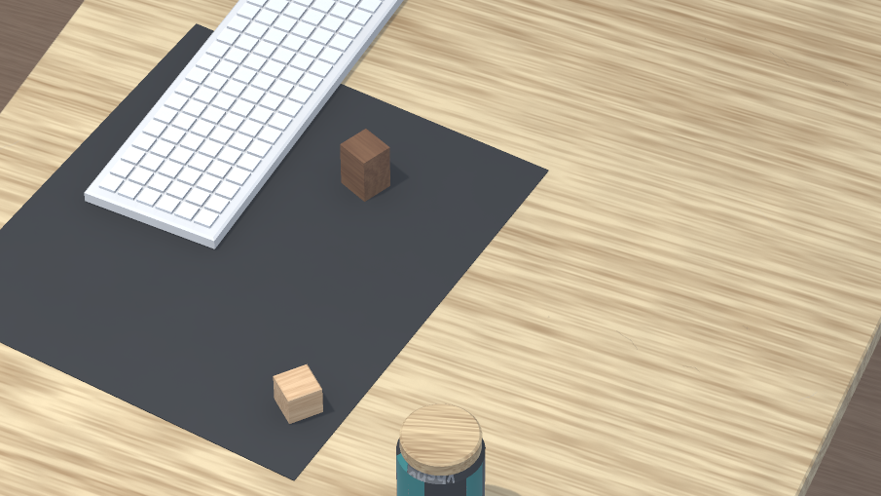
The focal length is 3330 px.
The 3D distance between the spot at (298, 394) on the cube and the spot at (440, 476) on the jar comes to 0.2 m.
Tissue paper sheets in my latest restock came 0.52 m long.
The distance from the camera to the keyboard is 3 m.
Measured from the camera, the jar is 2.6 m away.
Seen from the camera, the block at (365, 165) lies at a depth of 2.9 m.
